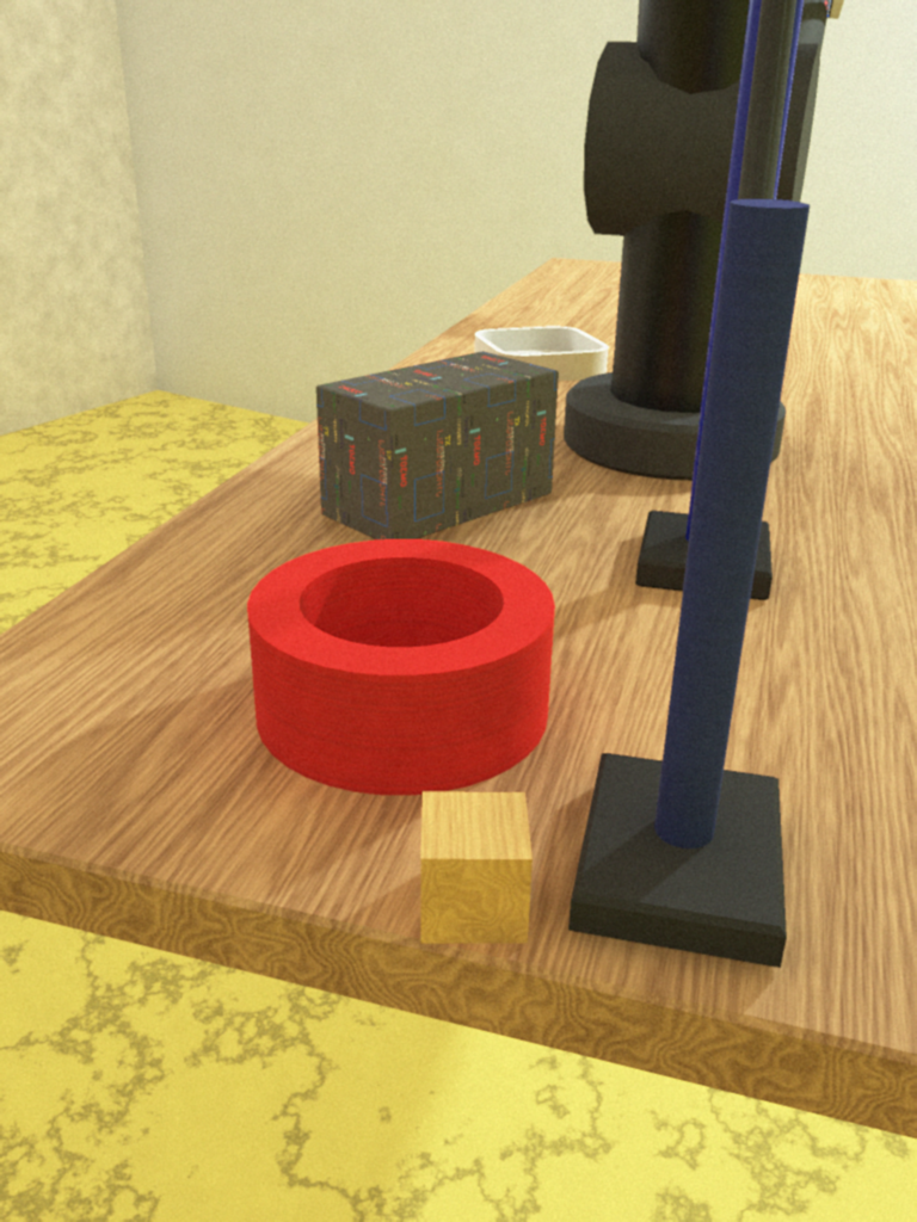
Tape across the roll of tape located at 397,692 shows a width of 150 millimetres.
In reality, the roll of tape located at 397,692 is 150 millimetres wide.
